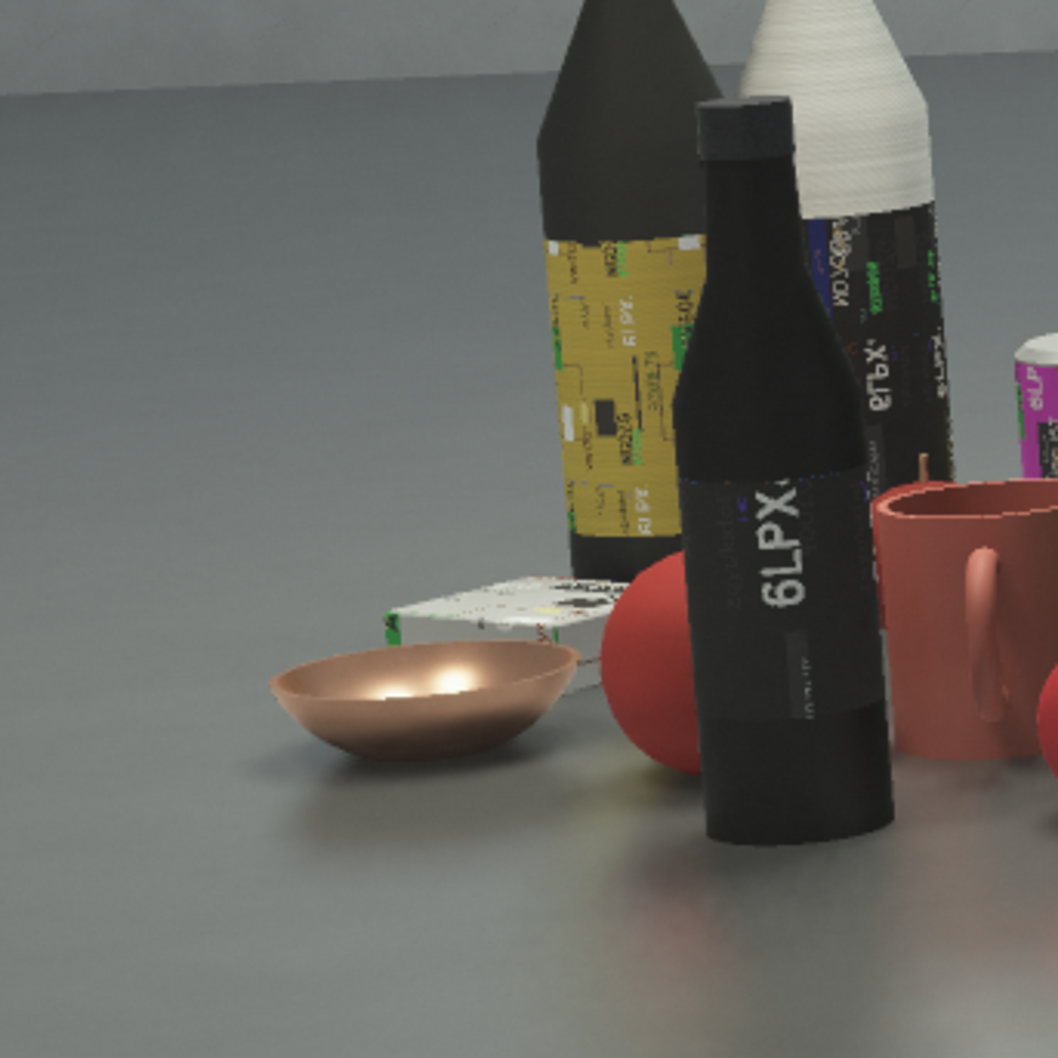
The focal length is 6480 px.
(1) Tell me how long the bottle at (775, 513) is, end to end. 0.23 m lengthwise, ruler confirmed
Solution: 0.23 m
